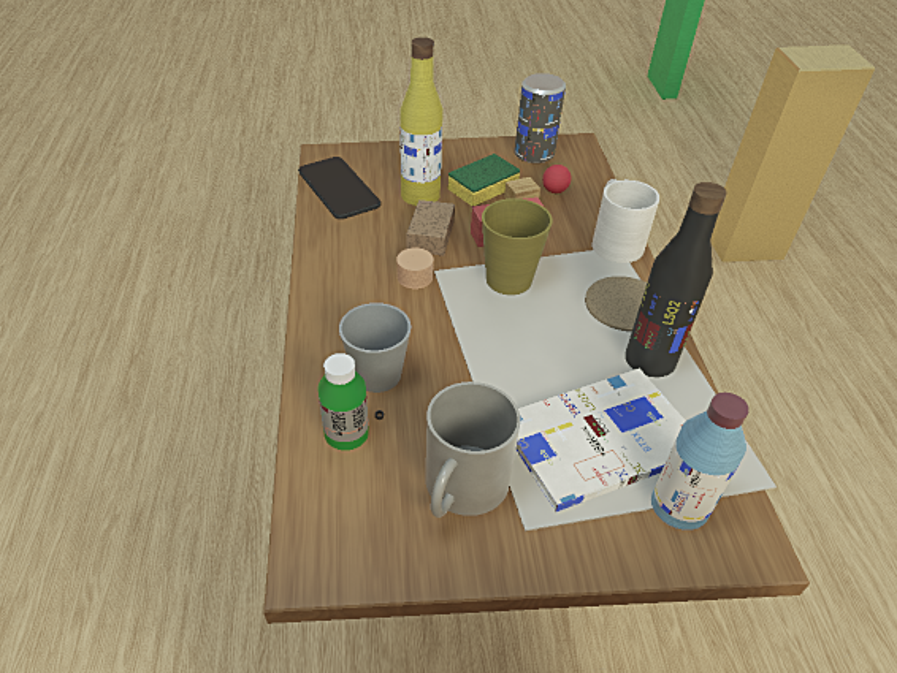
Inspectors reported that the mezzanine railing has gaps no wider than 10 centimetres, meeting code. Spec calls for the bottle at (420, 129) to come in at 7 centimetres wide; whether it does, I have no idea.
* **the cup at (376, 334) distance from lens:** 84 centimetres.
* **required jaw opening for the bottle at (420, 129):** 5 centimetres.
